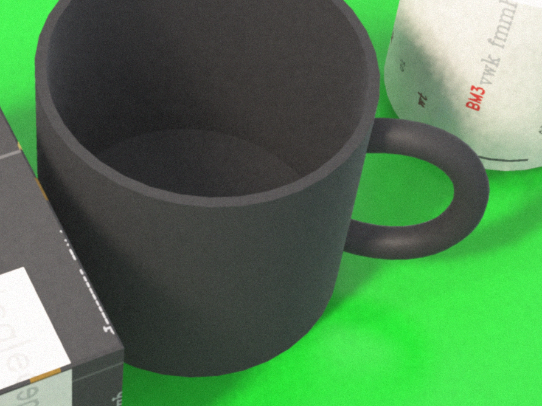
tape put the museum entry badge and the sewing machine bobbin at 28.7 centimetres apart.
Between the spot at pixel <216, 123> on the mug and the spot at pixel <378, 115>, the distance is 5.6 centimetres.
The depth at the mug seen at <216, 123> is 53.5 centimetres.
